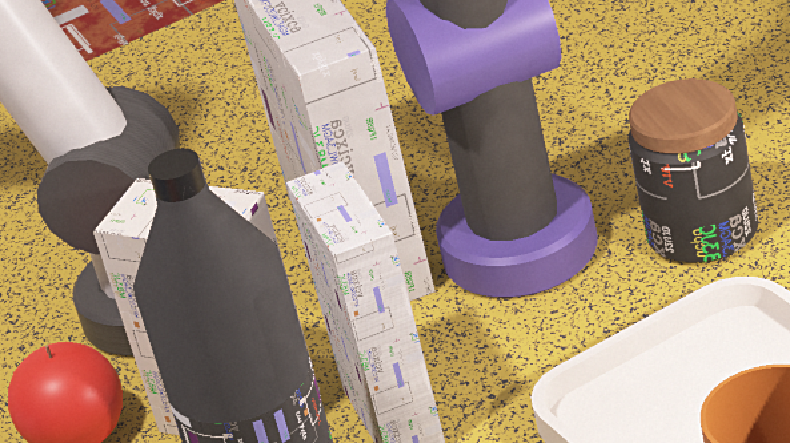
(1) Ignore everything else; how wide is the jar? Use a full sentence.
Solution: Edge to edge, the jar spans 7 cm.
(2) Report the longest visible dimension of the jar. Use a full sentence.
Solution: The overall length of the jar works out to 12 cm.
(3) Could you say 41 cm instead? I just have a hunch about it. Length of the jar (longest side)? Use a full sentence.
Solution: The span of the jar along its longest direction is 12 cm.
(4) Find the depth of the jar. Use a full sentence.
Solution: The camera is separated from the jar by 175 cm.
